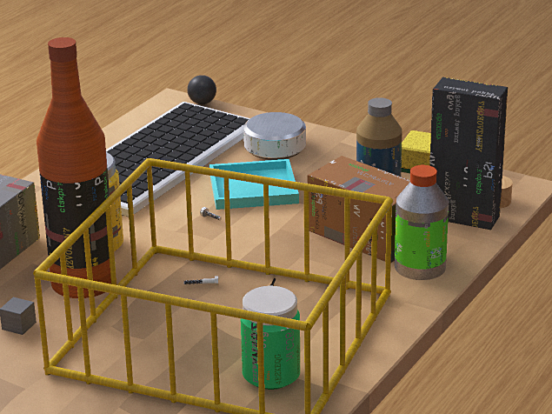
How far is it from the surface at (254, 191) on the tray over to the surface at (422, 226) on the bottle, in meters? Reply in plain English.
Between the surface at (254, 191) on the tray and the surface at (422, 226) on the bottle, the distance is 0.3 m.
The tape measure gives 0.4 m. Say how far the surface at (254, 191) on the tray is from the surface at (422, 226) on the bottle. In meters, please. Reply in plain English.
From the surface at (254, 191) on the tray to the surface at (422, 226) on the bottle it is 0.4 m.
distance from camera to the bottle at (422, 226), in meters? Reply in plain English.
Along the camera's viewing axis, the bottle at (422, 226) is 2.26 m out.
